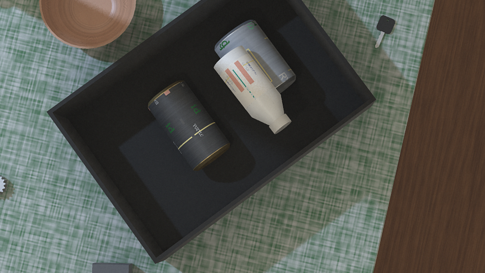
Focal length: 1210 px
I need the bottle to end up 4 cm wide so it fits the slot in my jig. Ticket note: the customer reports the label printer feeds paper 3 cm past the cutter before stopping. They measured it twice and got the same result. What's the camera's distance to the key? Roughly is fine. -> 181 cm
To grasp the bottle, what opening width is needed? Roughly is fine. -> 5 cm
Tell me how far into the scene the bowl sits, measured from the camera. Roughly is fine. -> 182 cm
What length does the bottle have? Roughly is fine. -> 13 cm
